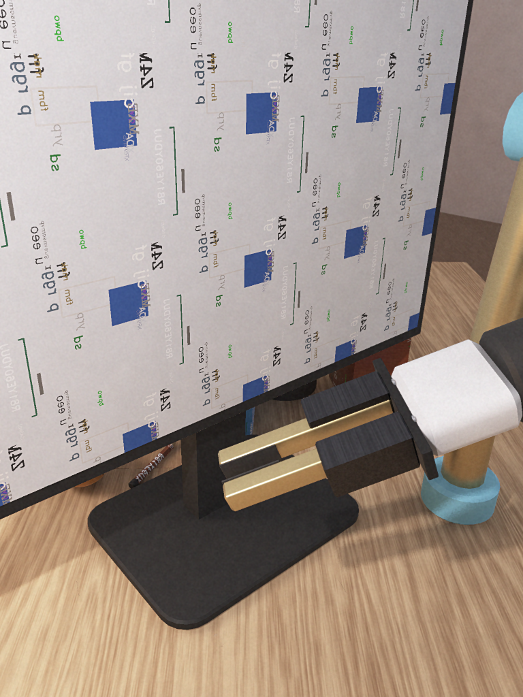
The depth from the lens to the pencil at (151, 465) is 64cm.
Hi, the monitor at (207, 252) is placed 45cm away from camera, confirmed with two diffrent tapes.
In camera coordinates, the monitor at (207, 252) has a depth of 45cm.
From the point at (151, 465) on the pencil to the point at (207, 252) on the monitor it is 29cm.
